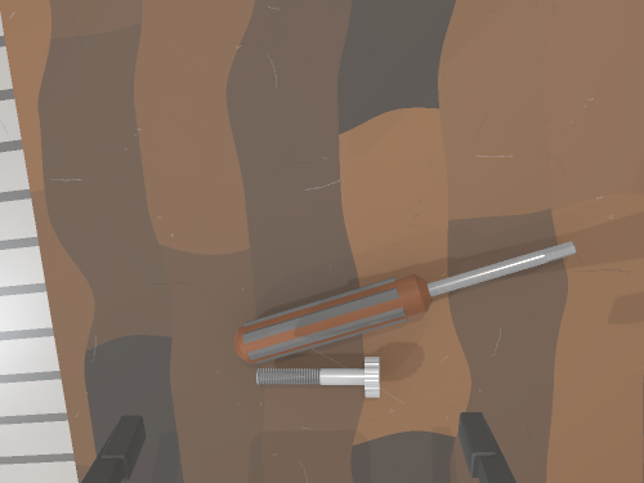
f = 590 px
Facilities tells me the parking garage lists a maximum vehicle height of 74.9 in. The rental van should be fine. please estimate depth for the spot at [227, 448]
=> Approximately 9.2 in.
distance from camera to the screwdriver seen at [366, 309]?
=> Approximately 7.9 in.
